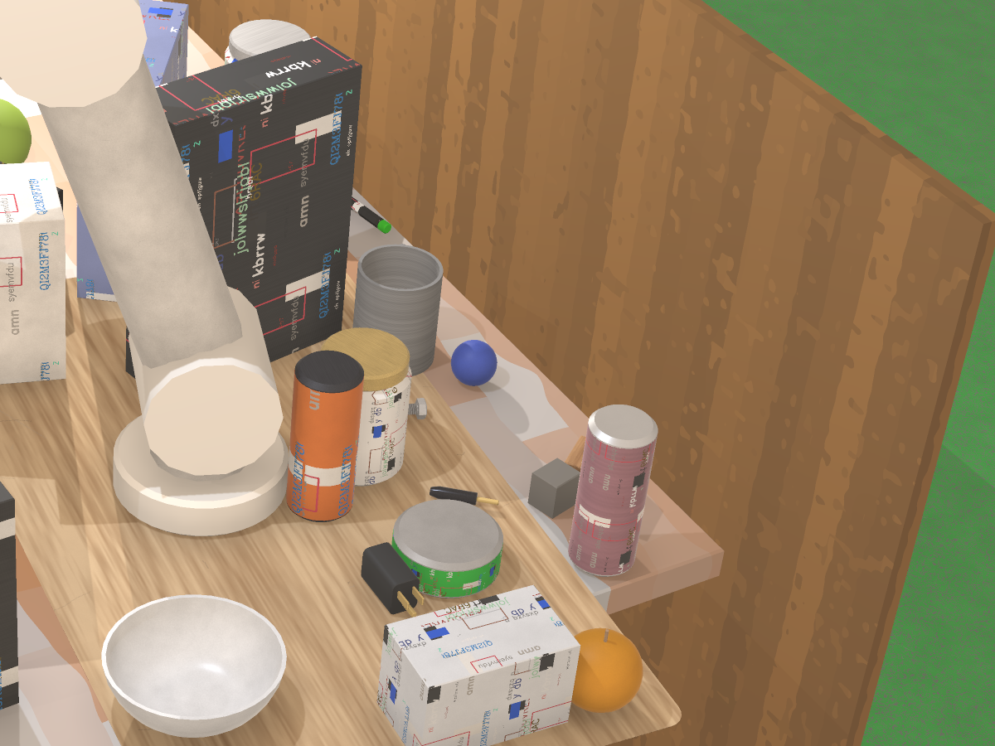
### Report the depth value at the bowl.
1.67 metres

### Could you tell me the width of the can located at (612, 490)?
0.05 metres

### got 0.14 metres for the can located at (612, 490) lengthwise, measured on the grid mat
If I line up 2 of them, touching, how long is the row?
0.28 metres

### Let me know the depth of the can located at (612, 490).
1.76 metres

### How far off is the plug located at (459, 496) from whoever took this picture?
1.86 metres

